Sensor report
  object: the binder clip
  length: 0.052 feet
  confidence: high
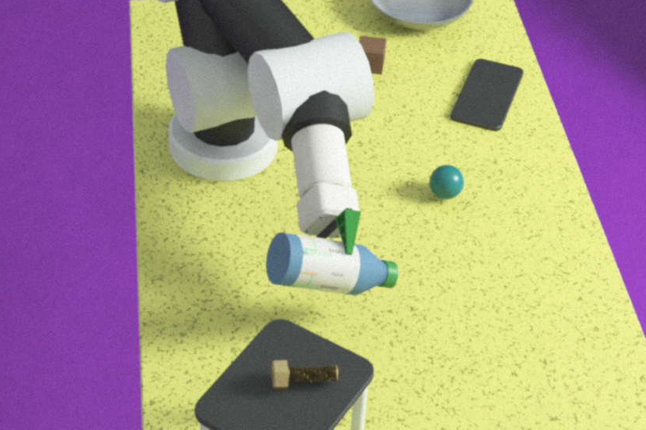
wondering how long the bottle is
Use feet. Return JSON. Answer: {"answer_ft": 0.5}
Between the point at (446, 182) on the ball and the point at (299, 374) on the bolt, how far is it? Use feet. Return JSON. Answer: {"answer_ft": 1.5}
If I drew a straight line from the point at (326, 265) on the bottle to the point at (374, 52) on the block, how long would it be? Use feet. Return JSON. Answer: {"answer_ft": 1.7}
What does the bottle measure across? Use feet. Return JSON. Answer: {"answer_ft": 0.2}
